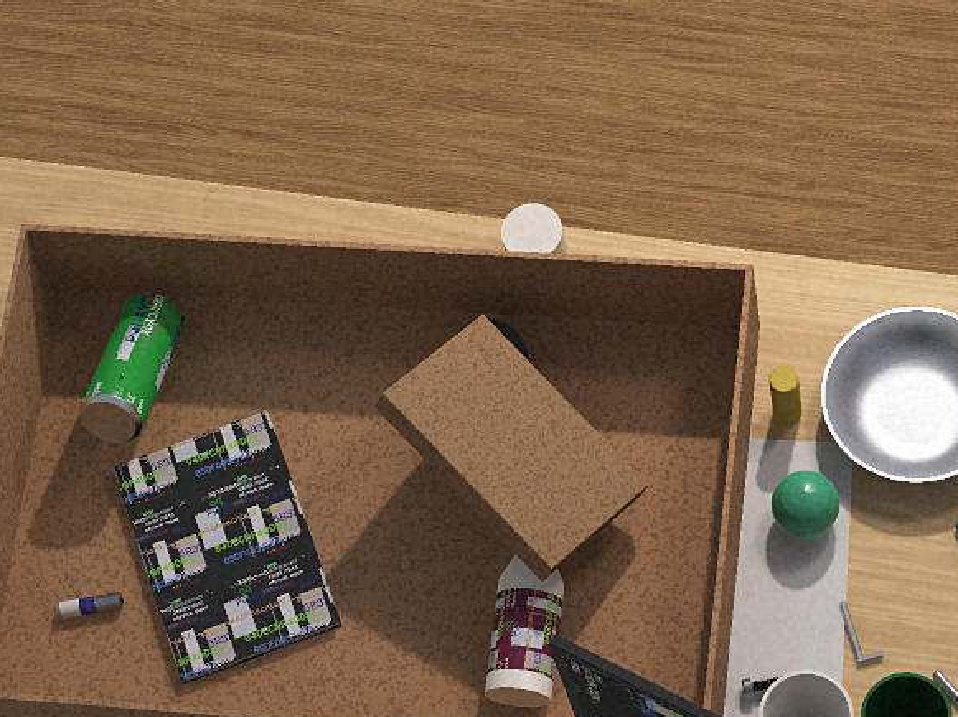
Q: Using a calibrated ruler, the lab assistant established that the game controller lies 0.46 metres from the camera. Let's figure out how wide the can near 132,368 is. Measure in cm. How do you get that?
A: Distance ≈ 251.5 cm
Opposite edges: (102, 354), (160, 380)
Apparent size = √((160 - 102)² + (380 - 354)²) = 64 px
Focal length ≈ 3090 px
Actual size = distance · apparent size / focal length = 251.5 · 64 / 3090 = 5.2 cm
